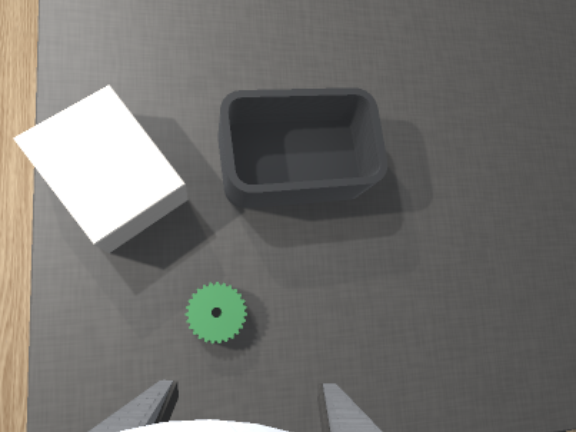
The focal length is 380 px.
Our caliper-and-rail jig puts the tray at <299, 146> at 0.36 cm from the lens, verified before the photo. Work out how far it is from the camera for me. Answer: I think there's been a mix-up: it looks like 0.365 metres, not 0.36 cm.
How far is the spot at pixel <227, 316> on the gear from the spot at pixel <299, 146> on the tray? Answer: ~0.169 metres.
